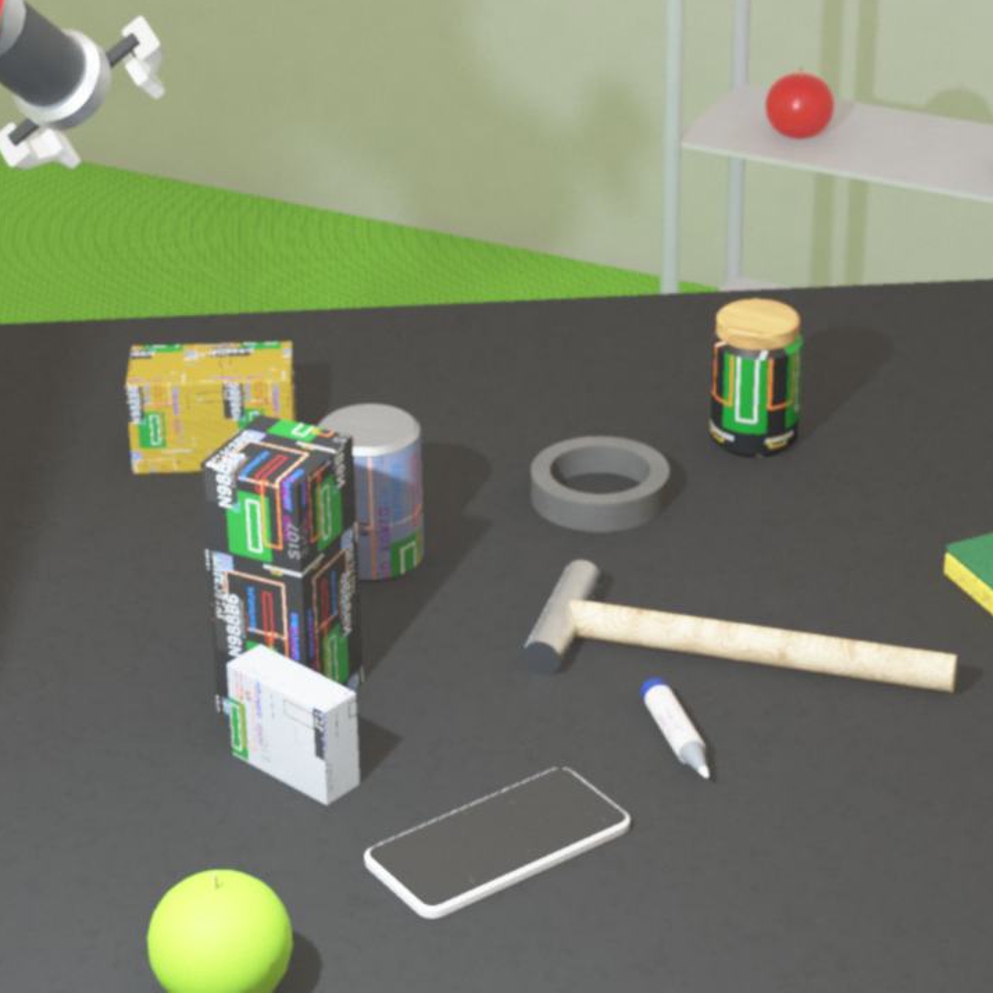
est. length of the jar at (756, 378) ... 0.12 m
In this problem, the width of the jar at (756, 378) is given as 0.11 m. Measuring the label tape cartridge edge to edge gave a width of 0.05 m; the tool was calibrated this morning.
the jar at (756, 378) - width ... 0.11 m
